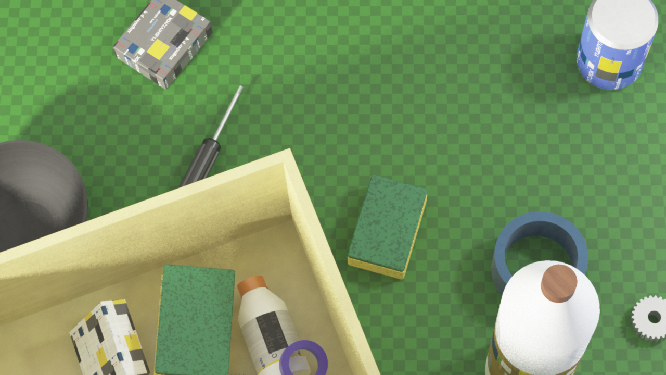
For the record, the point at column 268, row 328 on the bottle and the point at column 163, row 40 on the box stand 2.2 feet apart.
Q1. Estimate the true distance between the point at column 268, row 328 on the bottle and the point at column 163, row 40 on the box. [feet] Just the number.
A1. 2.2

